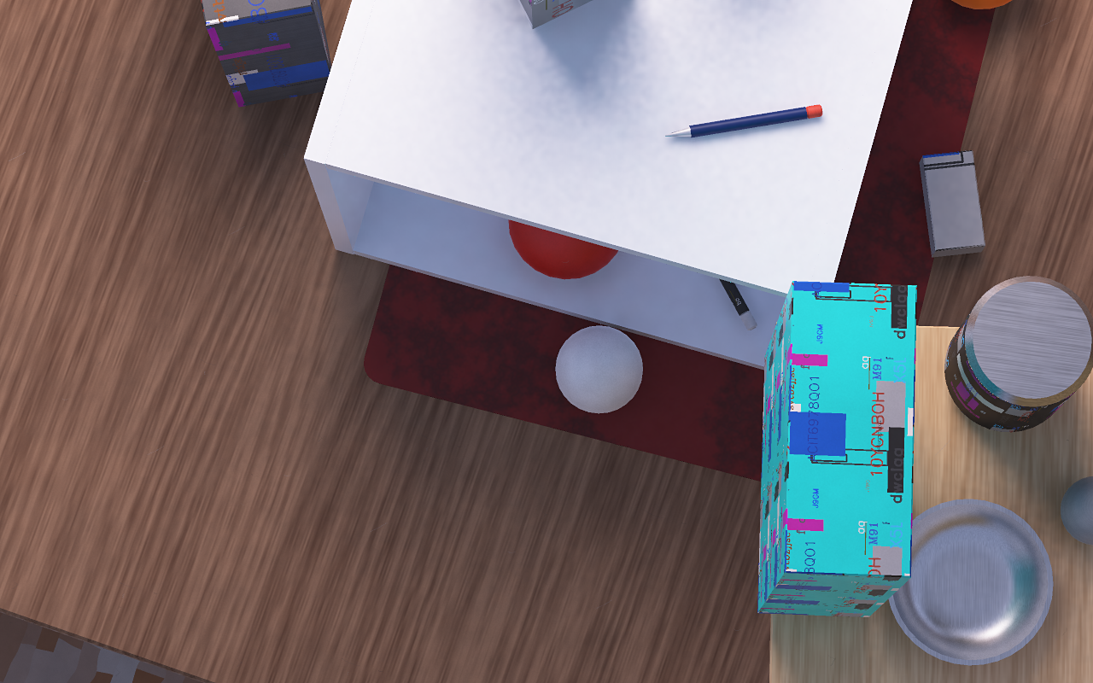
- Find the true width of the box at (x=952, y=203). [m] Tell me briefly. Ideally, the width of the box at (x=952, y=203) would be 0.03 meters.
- 0.04 meters, roughly.
